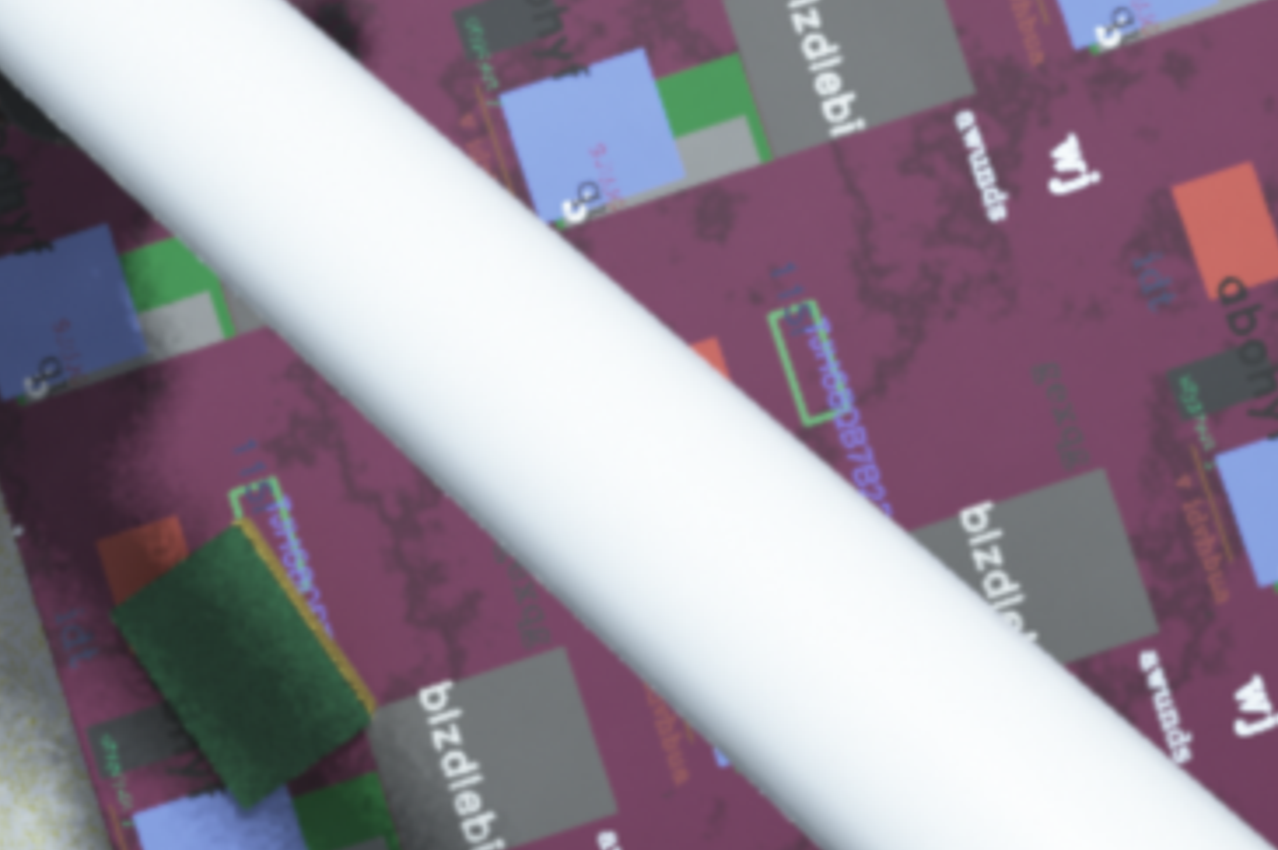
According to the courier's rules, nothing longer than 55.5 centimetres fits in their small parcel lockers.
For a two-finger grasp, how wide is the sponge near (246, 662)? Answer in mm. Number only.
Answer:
65
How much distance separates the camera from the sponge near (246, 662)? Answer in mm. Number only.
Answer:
954
